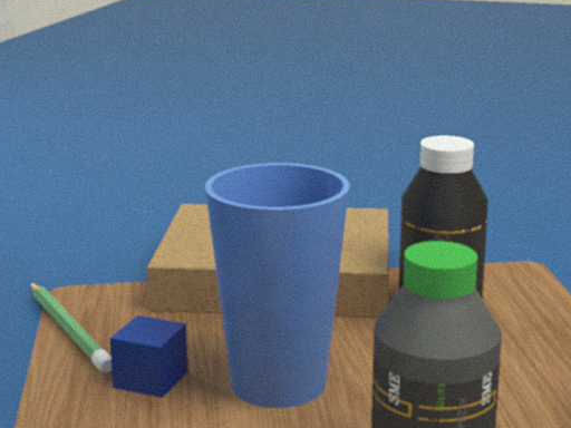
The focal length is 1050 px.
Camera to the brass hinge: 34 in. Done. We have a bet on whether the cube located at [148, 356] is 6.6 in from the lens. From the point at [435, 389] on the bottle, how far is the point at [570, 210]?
16.8 in
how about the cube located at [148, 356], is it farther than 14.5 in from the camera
yes
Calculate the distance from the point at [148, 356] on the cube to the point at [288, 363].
2.9 in
